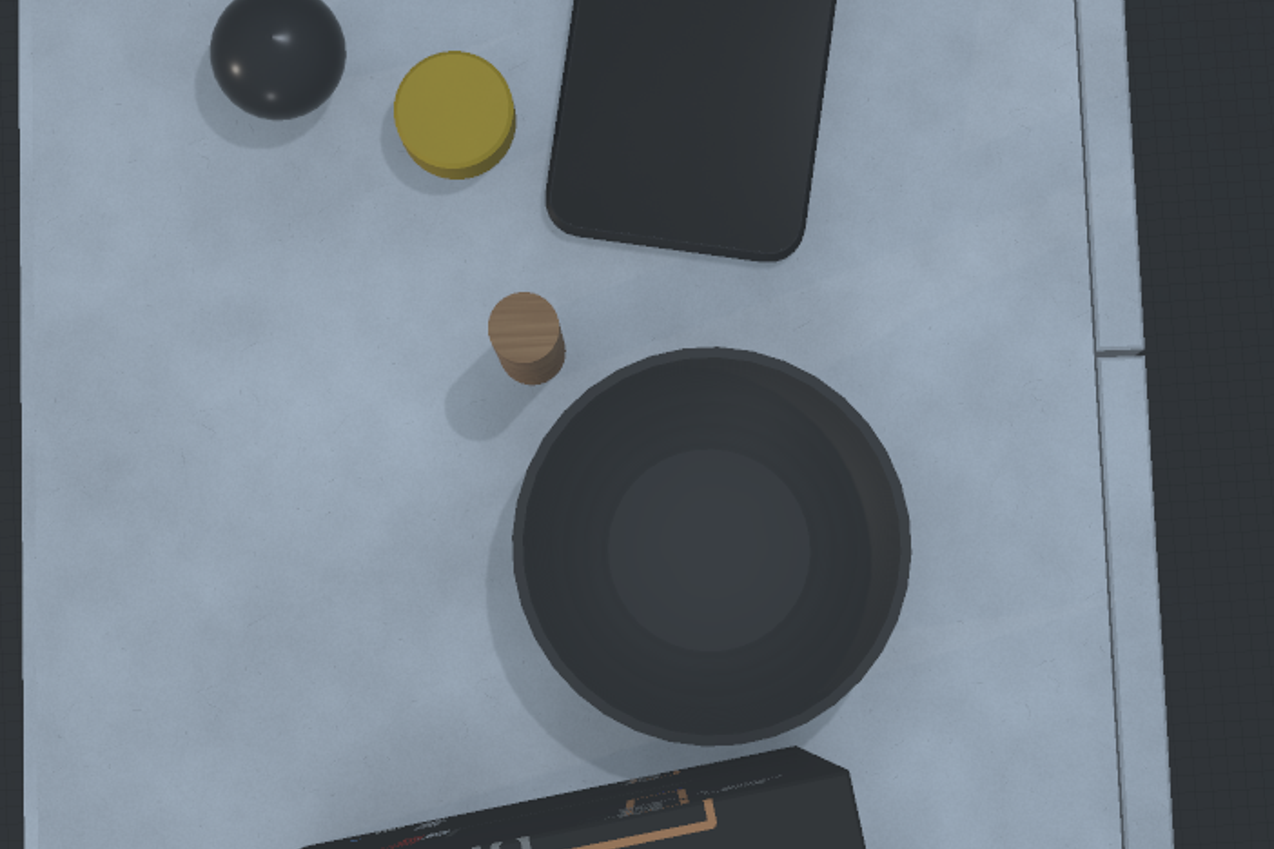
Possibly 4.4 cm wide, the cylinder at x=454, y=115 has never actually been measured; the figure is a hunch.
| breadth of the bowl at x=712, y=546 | 11.1 cm |
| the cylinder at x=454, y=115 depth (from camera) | 80.2 cm |
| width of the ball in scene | 3.9 cm |
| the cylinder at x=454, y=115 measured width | 3.5 cm |
